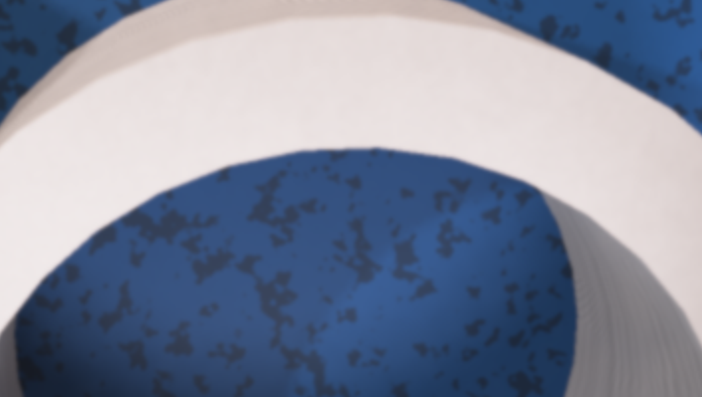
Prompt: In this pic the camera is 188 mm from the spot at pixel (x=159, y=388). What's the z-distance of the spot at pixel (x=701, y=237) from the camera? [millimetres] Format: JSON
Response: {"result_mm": 131}

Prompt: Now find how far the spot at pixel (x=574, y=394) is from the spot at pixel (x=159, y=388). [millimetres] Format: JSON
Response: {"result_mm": 66}

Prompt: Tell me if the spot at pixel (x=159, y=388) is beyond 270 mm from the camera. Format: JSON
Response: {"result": false}

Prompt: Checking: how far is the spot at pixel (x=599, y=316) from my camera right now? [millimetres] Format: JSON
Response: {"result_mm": 182}

